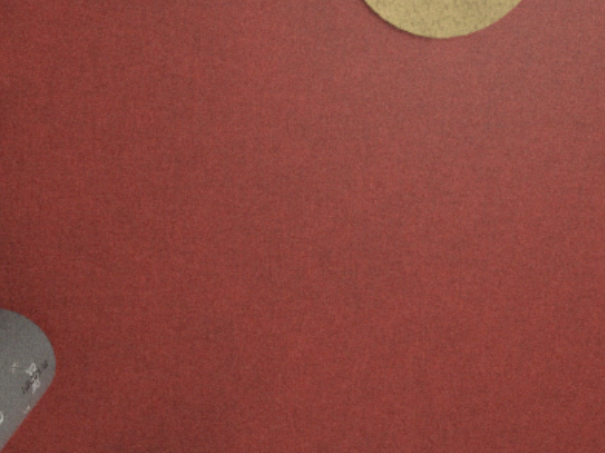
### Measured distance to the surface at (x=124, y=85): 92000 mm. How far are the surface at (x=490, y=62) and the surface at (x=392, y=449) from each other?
197 mm

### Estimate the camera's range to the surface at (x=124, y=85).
92000 mm can't be right. It looks like about 320 mm.

